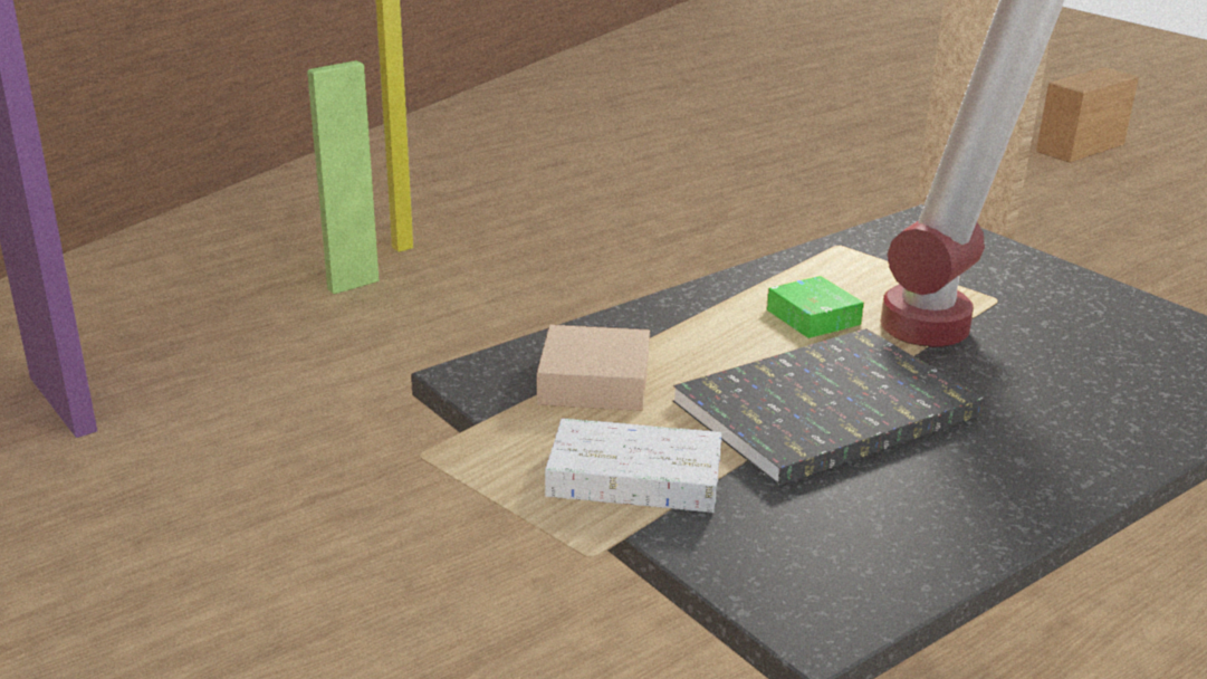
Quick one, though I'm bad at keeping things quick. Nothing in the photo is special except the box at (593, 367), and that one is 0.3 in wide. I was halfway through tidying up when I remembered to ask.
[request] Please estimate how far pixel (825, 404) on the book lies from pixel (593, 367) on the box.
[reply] roughly 0.7 ft
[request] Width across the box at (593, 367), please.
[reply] It looks closer to 0.3 ft, so I'd double-check that 0.3 in.
